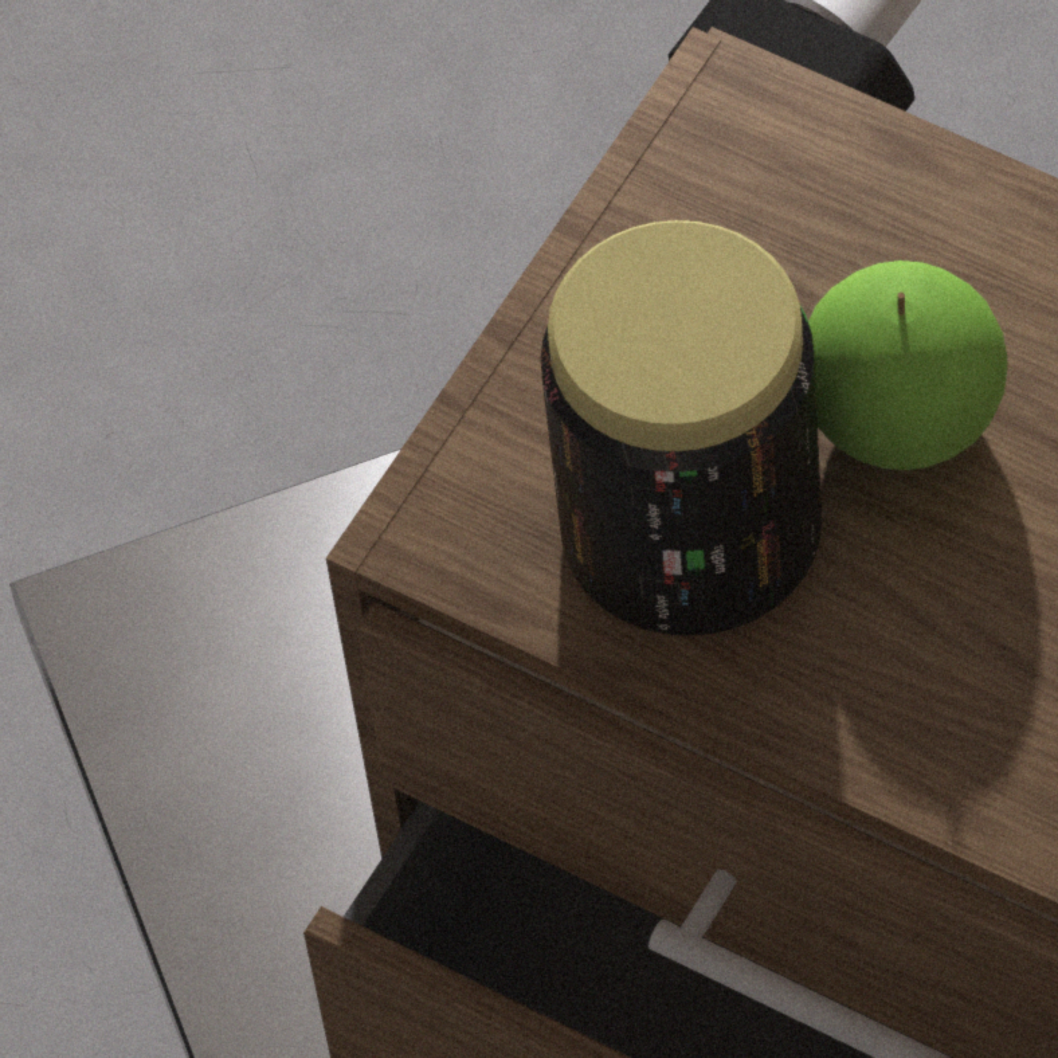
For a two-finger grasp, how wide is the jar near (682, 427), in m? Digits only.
0.09

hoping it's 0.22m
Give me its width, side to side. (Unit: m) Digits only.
0.09

